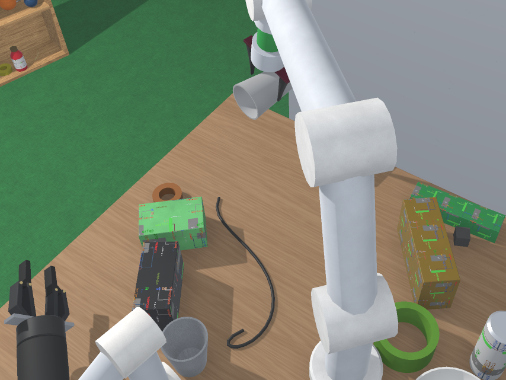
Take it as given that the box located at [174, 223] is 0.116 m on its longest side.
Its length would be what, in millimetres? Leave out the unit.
116

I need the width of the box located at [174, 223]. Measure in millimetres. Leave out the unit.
77

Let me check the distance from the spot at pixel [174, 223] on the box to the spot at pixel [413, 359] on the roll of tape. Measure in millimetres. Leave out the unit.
468

